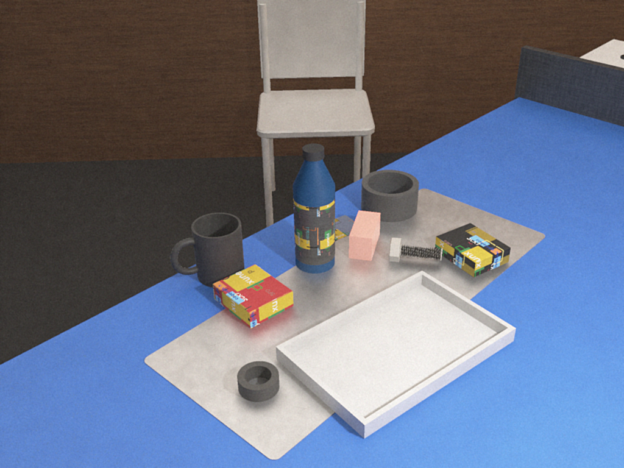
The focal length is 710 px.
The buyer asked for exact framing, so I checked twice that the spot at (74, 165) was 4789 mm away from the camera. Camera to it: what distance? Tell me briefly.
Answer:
It's 4789 mm, as stated.
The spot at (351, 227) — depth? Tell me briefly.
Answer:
Depth: 1609 mm.
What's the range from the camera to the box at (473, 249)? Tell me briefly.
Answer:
That's 1461 mm.
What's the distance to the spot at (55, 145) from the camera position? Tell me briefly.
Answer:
4775 mm.
